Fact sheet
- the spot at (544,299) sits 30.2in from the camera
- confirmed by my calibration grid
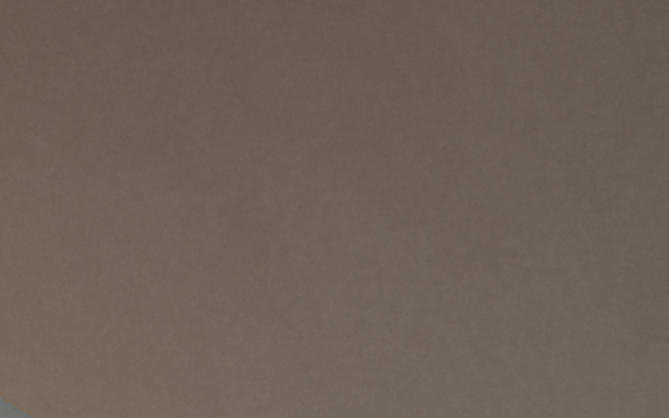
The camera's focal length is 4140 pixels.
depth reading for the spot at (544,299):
30.2in.
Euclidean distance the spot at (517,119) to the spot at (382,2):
1.3in.
